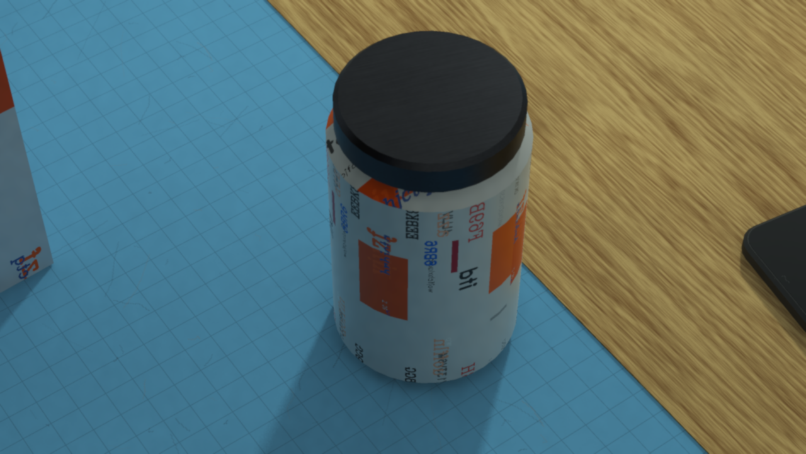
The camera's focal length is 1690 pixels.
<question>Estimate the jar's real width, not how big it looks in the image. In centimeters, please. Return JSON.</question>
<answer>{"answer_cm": 7.4}</answer>
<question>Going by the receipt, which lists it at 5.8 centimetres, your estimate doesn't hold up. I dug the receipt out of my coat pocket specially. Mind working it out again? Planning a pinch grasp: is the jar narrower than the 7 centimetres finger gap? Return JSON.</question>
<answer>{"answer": true}</answer>
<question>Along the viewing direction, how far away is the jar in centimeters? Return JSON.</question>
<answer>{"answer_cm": 46.9}</answer>
